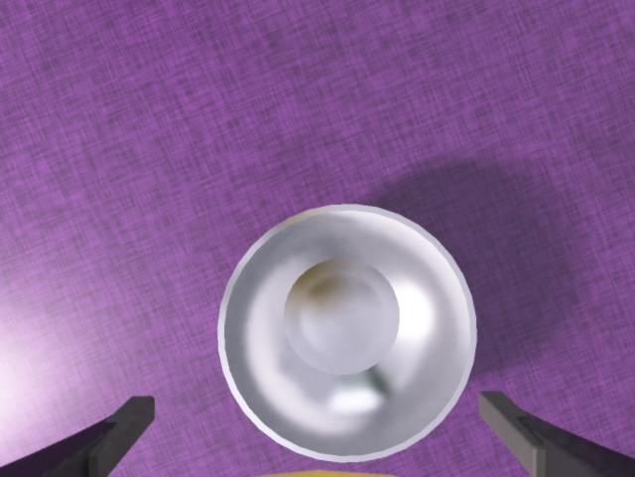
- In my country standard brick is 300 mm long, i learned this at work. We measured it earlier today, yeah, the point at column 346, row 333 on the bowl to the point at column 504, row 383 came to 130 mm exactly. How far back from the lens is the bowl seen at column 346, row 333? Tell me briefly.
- The depth is 309 mm.
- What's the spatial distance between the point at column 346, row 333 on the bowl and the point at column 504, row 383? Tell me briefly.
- That's given as 130 mm.
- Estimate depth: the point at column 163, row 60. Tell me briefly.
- That's 309 mm.
